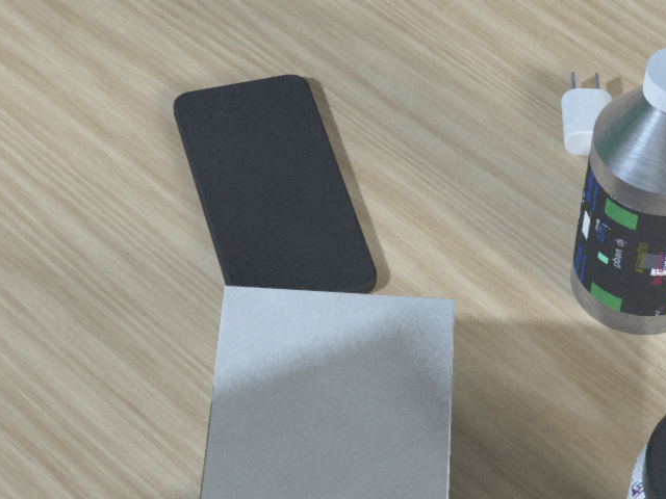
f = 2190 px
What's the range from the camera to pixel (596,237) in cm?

103.2 centimetres.

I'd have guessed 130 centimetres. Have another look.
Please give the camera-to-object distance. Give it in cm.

103.2 centimetres.

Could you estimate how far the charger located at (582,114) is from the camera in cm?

113.4 centimetres.

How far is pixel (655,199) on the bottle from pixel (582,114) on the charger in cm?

15.3 centimetres.

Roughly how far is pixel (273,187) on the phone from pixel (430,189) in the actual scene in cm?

8.1 centimetres.

